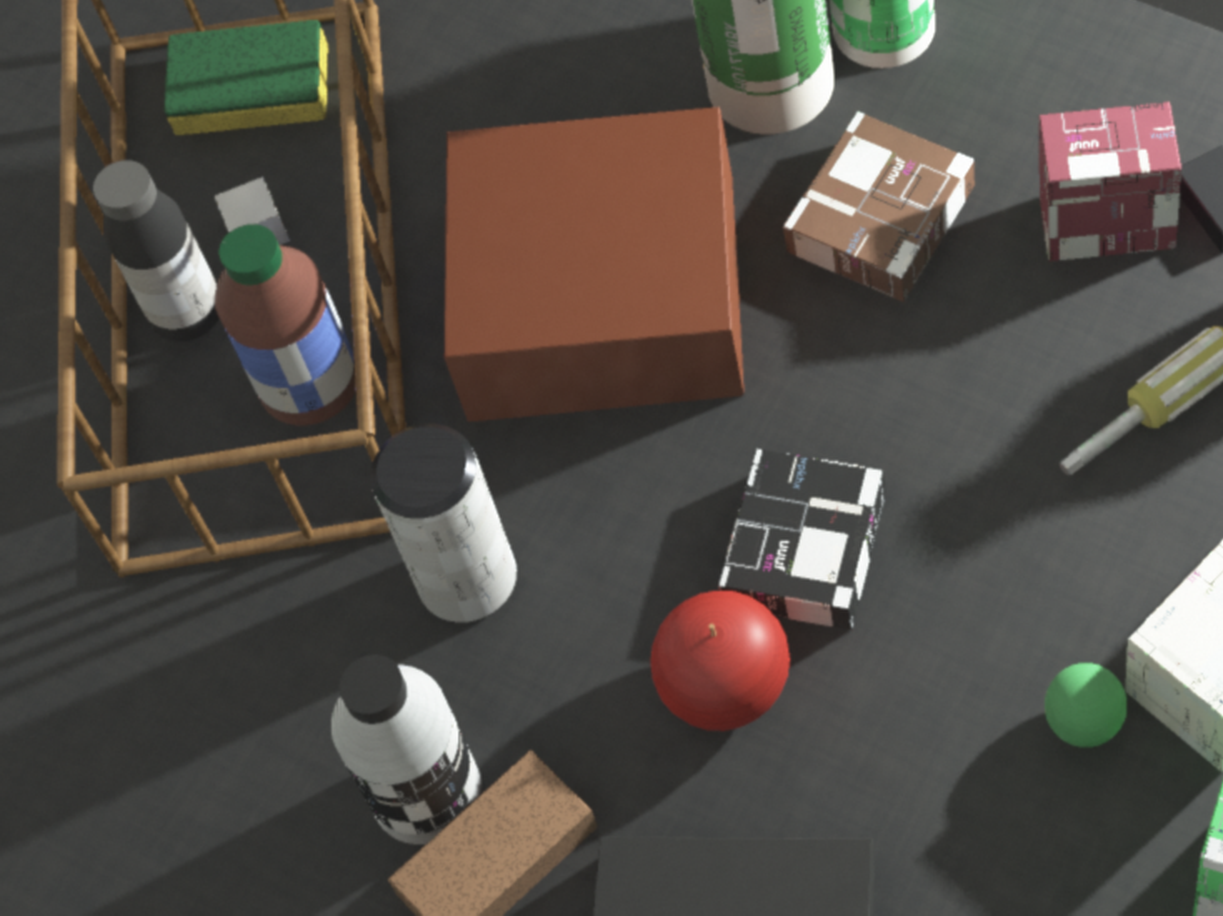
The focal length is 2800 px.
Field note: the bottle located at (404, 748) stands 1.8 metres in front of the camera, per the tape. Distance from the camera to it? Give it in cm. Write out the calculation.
Distance ≈ 180.0 cm (given)
There's nothing to calculate: the depth is 180.0 cm.
